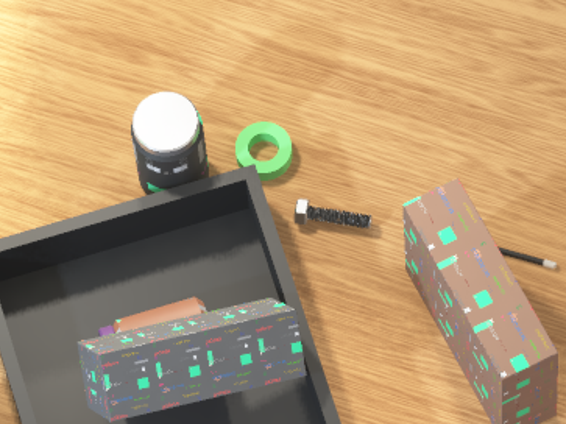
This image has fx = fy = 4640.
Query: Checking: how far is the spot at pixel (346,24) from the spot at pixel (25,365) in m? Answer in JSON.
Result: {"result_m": 0.5}
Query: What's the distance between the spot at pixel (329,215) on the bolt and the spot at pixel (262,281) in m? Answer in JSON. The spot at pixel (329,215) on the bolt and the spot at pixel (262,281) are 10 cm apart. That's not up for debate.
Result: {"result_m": 0.1}
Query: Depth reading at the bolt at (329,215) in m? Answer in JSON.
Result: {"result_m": 4.93}
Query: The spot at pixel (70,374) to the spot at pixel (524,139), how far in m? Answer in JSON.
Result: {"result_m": 0.55}
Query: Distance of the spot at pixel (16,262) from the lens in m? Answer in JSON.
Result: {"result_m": 4.91}
